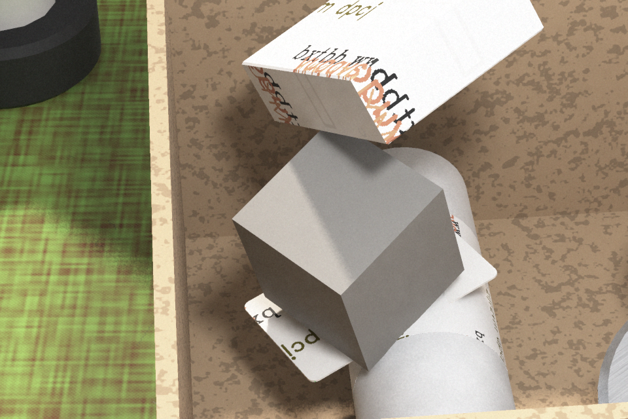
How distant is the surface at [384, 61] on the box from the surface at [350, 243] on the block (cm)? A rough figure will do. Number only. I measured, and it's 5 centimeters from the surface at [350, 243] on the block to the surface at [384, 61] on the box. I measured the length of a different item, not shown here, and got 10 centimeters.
5
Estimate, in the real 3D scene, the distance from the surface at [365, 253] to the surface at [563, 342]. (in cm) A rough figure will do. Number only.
11
